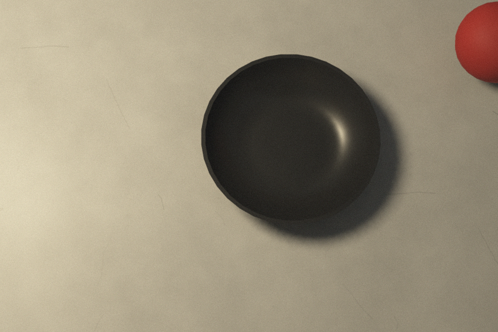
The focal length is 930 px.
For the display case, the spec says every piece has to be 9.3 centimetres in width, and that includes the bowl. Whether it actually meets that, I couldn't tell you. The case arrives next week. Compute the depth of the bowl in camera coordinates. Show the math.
Physical size ~ 12.9 cm
Opposite edges: (201, 139), (380, 139)
Apparent size = 380 - 201 = 179 px
Depth = focal length * physical size / apparent size = 930 * 12.9 / 179 = 67.0 cm
